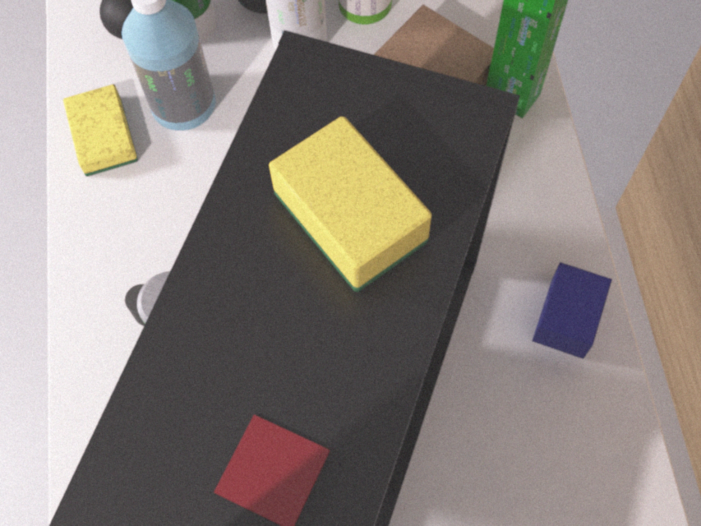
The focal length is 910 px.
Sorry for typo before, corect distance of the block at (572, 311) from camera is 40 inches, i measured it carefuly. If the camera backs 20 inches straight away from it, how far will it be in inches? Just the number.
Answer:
60
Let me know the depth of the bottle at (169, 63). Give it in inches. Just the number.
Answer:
41.7
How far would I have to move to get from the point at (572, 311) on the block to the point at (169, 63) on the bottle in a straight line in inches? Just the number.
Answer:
21.3
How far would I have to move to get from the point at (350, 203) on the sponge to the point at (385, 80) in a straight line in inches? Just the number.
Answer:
6.2
